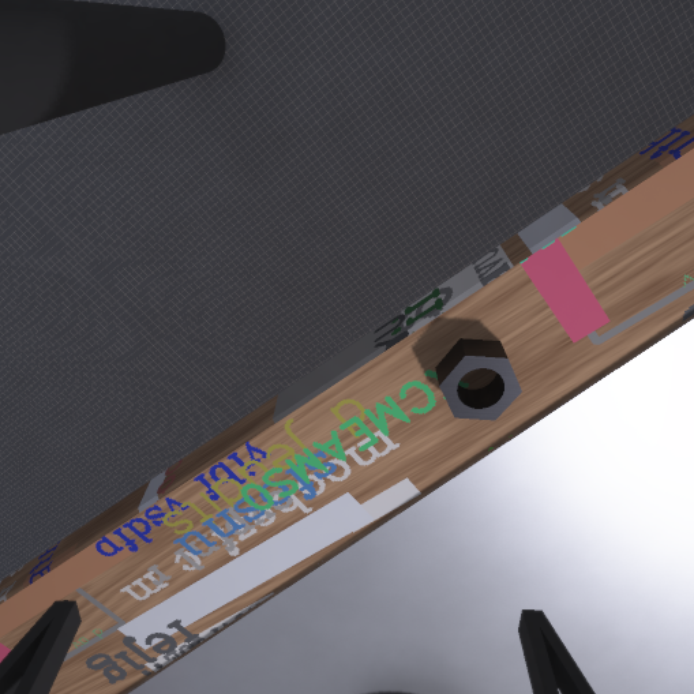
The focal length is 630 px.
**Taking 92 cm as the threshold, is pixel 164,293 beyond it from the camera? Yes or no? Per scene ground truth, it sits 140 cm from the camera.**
yes

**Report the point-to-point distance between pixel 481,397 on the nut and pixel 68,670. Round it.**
36 cm

